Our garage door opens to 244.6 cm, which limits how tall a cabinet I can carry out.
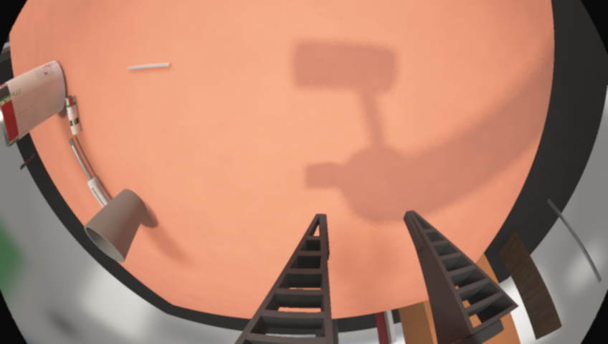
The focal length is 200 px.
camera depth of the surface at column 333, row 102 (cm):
14.2
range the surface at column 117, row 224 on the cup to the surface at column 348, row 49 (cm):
28.6
